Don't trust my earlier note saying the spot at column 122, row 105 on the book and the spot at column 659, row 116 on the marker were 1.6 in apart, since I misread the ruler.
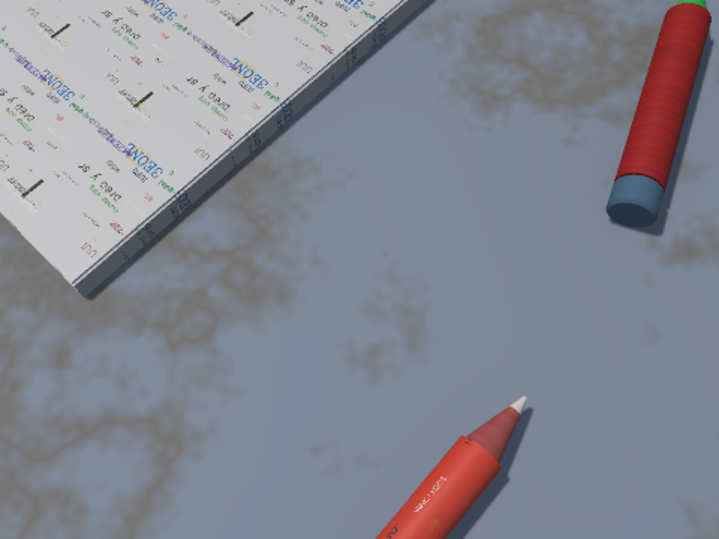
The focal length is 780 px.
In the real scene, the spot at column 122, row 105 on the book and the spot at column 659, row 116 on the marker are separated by 7.4 in, point to point.
